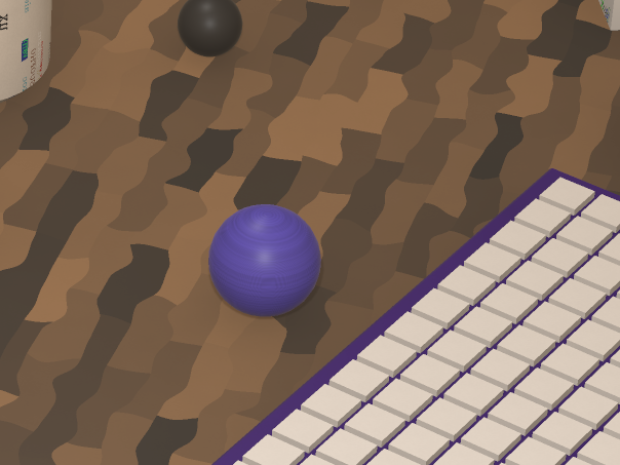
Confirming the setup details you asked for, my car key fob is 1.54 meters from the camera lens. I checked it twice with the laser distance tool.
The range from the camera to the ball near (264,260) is 1.58 meters.
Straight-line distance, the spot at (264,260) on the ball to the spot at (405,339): 0.06 meters.
